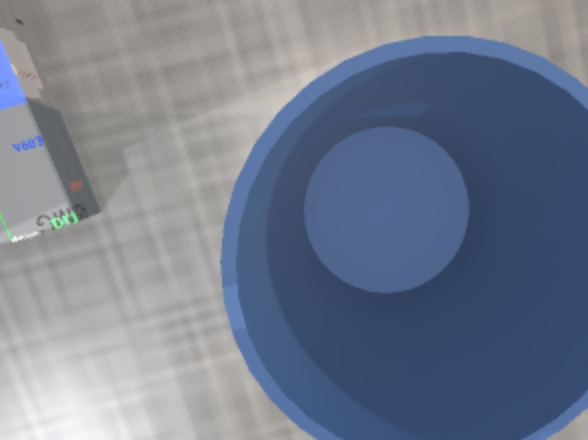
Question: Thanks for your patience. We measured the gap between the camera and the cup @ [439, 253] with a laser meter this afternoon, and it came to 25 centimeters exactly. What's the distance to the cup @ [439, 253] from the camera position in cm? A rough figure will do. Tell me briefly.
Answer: 25 centimeters.

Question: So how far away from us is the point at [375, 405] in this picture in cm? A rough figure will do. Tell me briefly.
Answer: 17 centimeters from the camera.

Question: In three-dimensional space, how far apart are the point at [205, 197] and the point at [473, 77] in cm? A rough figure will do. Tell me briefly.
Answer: 12 centimeters

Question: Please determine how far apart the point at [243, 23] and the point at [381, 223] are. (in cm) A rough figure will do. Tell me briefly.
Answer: Straight line: 8 centimeters.

